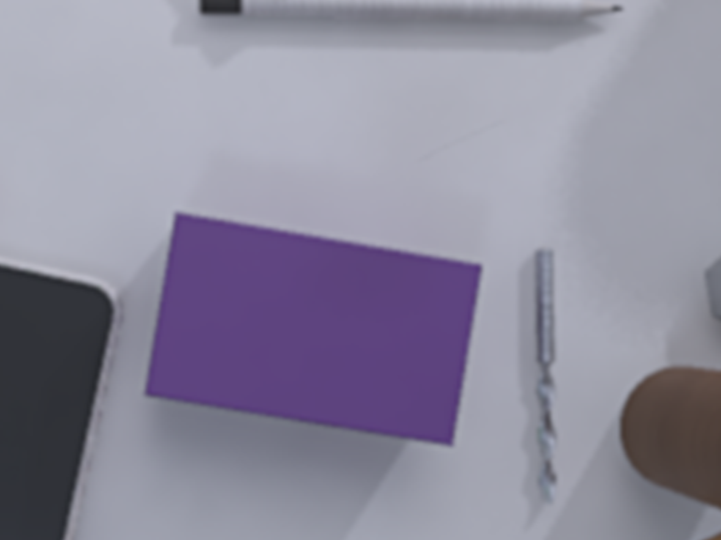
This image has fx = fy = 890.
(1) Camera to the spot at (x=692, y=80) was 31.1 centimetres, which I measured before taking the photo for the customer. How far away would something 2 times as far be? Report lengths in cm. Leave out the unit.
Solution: 62.2
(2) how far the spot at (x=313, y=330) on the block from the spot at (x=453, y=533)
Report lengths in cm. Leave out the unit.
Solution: 9.1
